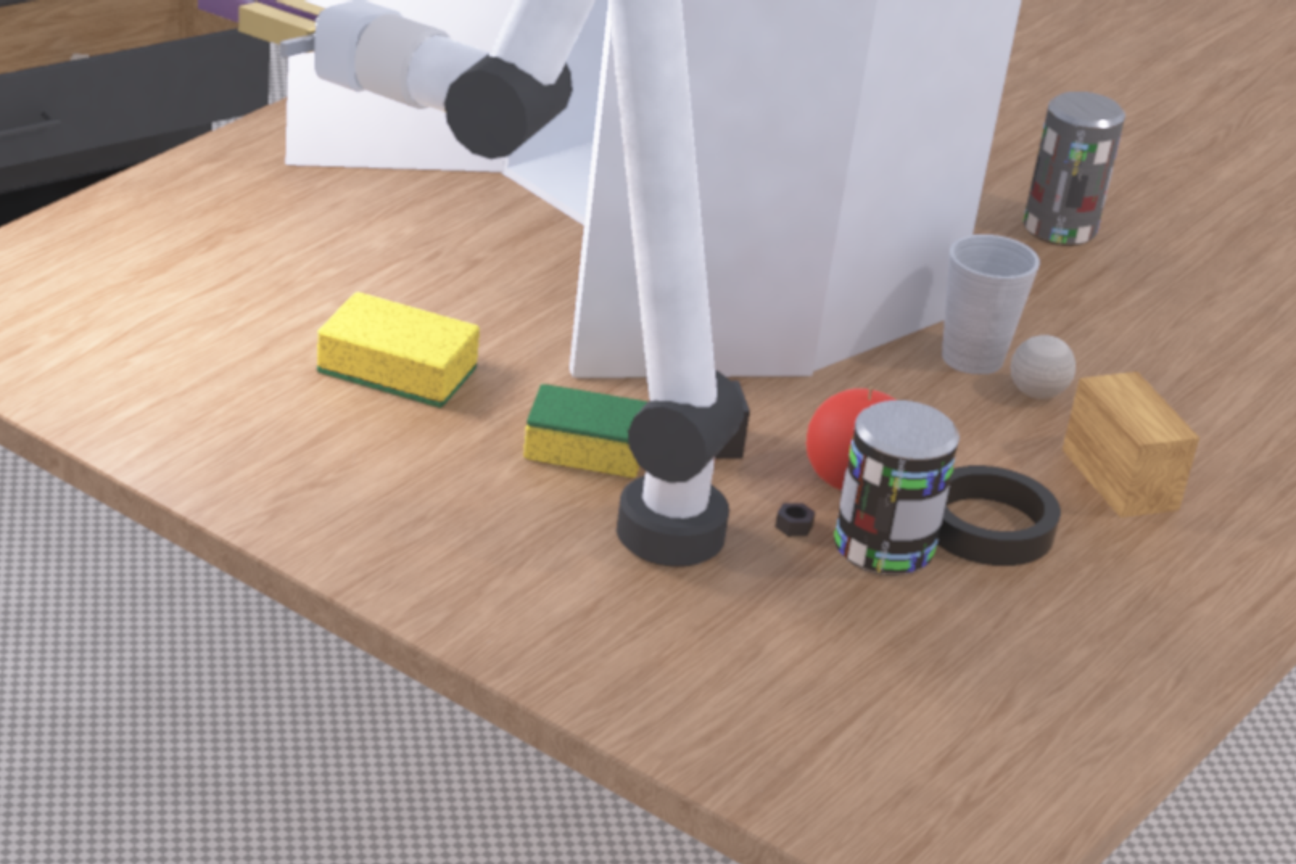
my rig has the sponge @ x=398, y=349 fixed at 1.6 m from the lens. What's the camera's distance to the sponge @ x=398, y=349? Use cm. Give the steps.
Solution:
Distance from the camera ≈ 160.0 cm (given)
Answer: 160.0 cm
